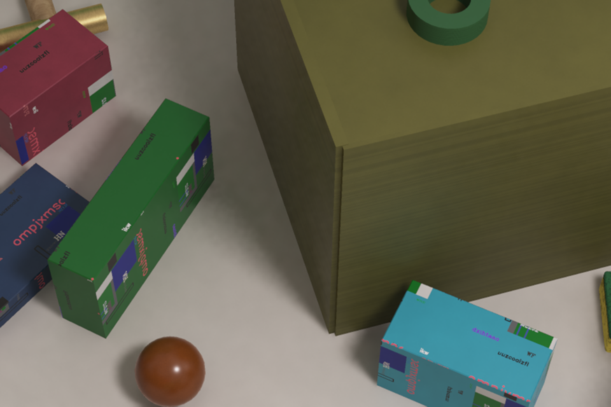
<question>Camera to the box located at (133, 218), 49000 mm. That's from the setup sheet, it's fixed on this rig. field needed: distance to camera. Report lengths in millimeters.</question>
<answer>49000 mm can't be right. It looks like about 1210 mm.</answer>
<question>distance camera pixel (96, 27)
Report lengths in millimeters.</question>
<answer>1425 mm</answer>
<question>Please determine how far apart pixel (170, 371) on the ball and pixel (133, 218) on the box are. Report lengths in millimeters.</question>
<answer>128 mm</answer>
